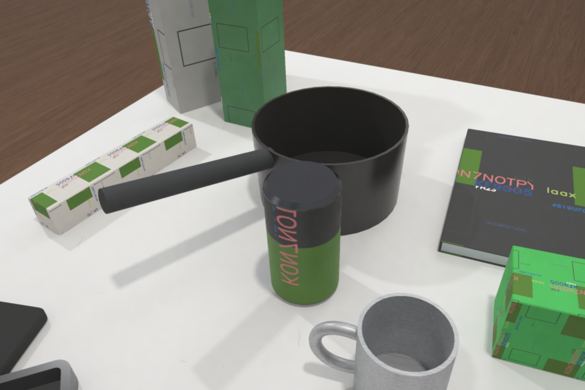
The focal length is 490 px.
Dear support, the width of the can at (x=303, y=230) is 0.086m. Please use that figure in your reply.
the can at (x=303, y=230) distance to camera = 0.543m
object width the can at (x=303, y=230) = 0.086m
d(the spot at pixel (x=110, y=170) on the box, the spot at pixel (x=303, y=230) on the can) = 0.403m
